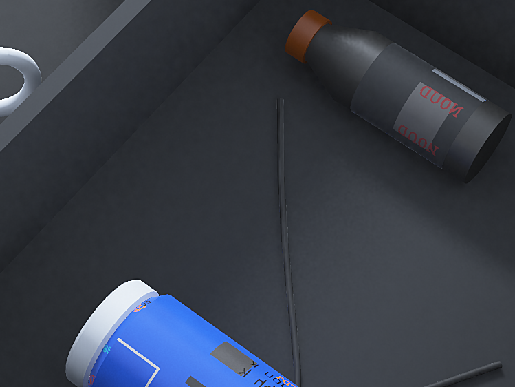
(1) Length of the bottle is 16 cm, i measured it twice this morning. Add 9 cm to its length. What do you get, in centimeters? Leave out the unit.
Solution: 25
